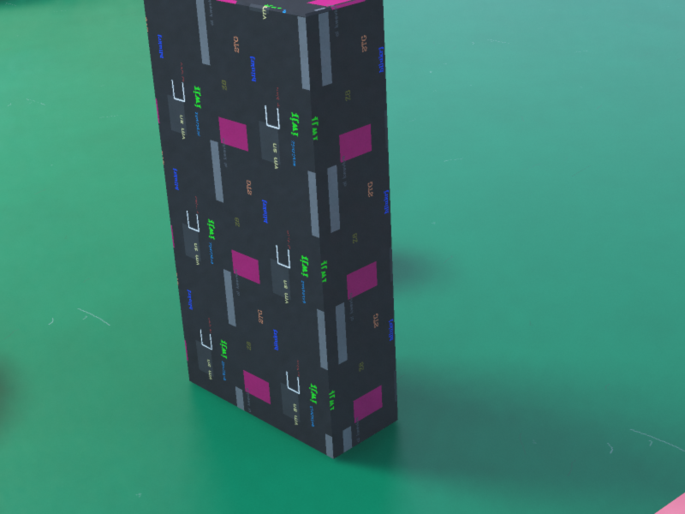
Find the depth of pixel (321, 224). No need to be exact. about 16 inches
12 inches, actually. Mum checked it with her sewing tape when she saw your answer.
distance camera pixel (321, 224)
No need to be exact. 12 inches
